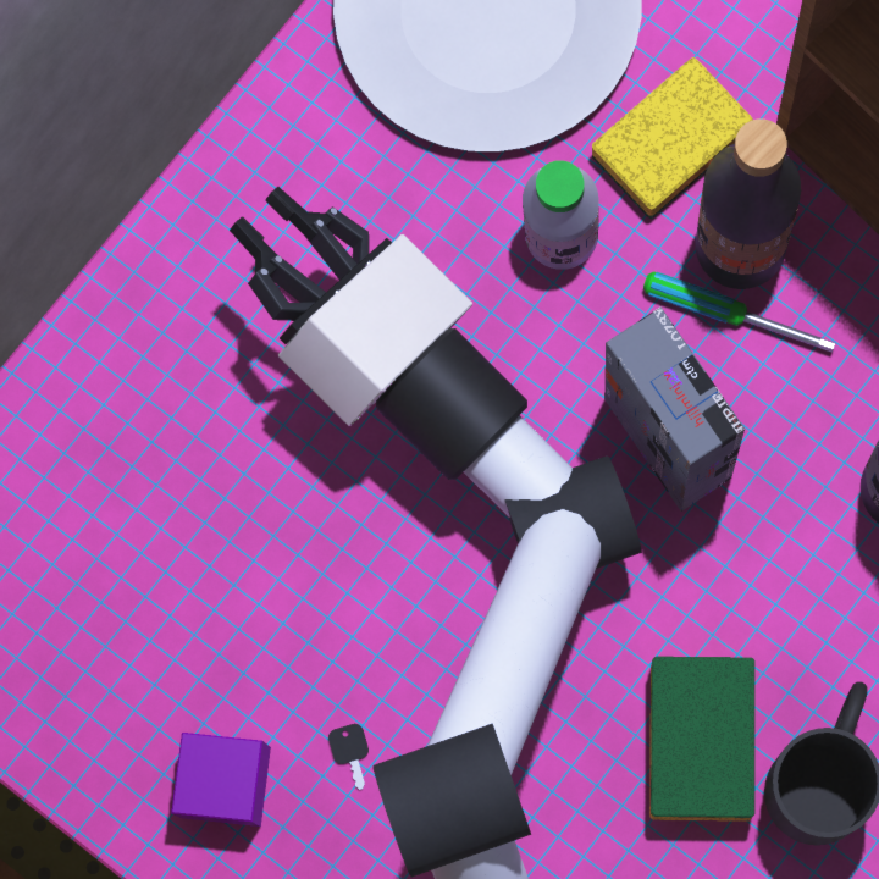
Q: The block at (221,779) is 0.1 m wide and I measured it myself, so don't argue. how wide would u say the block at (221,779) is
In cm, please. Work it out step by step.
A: Actual span ≈ 10.0 cm, as given
So the width is 10.0 cm.
